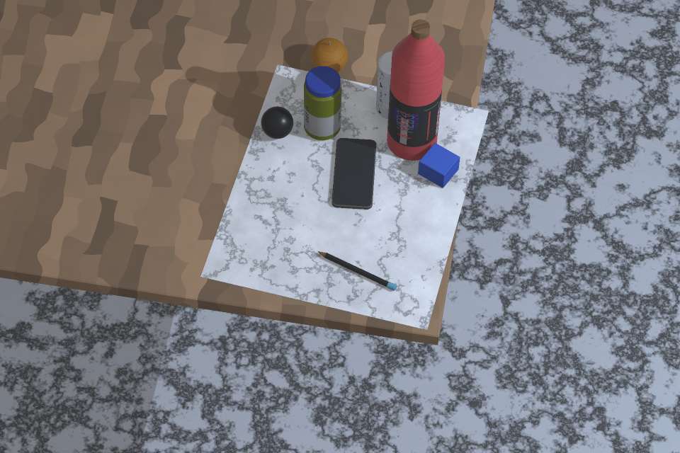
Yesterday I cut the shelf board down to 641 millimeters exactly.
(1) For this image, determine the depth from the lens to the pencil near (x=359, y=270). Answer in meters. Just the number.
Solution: 3.28
